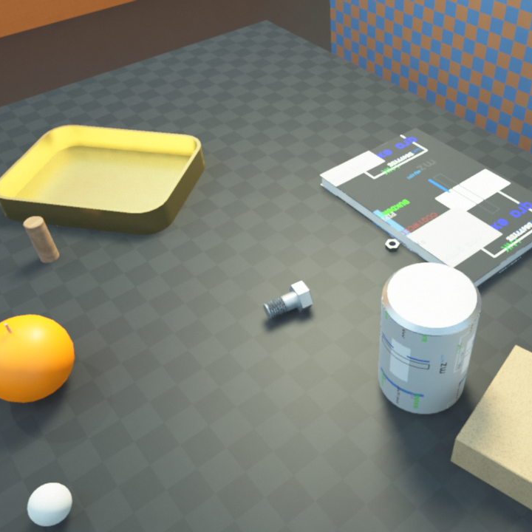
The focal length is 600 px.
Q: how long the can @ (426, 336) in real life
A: approx. 0.126 m
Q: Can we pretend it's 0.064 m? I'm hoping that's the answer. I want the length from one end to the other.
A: approx. 0.126 m
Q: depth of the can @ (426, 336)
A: approx. 0.423 m
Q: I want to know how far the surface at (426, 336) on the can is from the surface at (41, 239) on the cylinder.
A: approx. 0.424 m
